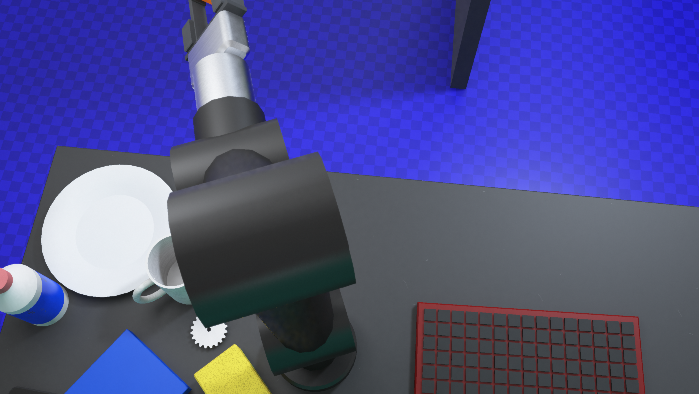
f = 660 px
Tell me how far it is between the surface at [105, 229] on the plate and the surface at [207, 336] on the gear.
It's about 0.228 metres.
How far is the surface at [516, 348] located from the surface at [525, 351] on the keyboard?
About 0.012 metres apart.
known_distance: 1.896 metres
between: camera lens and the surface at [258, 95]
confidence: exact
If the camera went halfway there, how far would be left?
That would be 0.948 metres.
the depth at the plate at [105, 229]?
0.971 metres.
